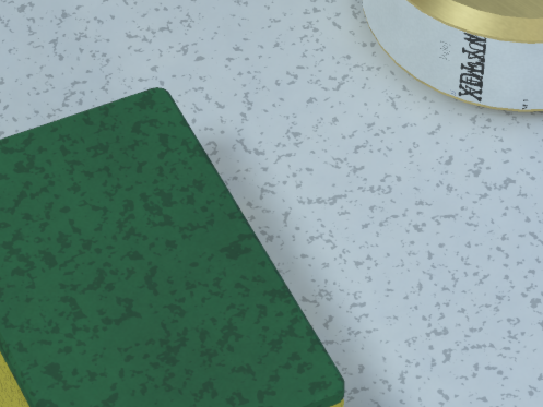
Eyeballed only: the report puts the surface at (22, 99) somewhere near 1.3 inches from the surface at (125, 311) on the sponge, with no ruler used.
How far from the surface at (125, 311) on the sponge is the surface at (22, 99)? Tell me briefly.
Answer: Approximately 4.3 inches.
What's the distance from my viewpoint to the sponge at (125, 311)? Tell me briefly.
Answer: 32.3 inches, roughly.
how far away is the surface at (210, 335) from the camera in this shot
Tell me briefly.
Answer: About 32.1 inches.
